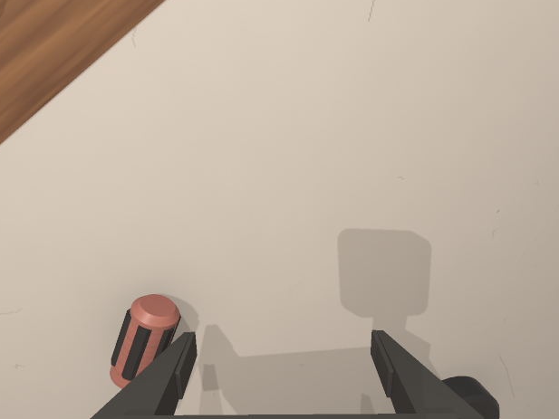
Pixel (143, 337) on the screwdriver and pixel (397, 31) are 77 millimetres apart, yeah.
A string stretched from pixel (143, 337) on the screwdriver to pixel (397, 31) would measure 77 millimetres.
